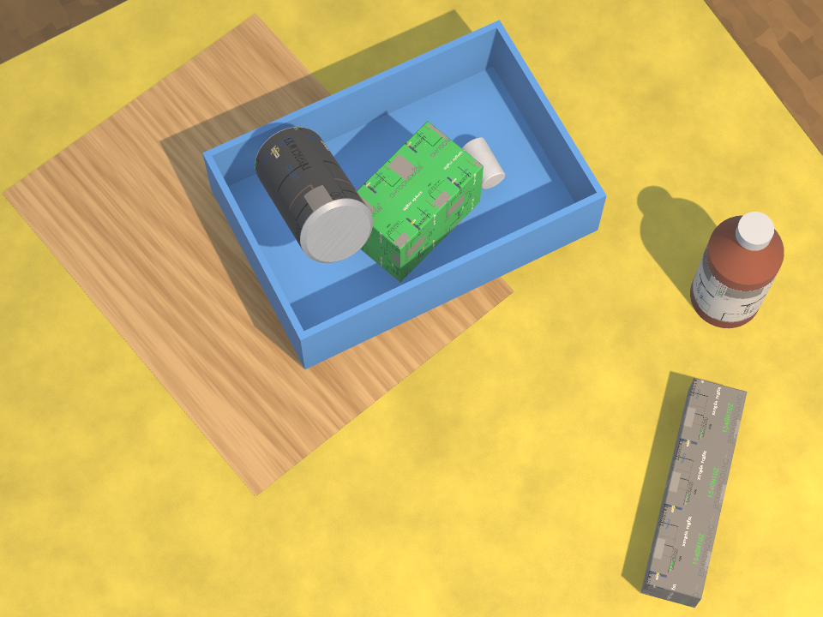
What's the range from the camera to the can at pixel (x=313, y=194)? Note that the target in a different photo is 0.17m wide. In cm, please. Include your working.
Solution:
Real size: about 6.5 cm
Opposite edges: (281, 215), (345, 173)
Size in pixels = sqrt((345 - 281)^2 + (215 - 173)^2) = 77 px
Focal length: about 1770 px
Depth = focal length * real size / size in pixels = 1770 * 6.5 / 77 = 149.4 cm
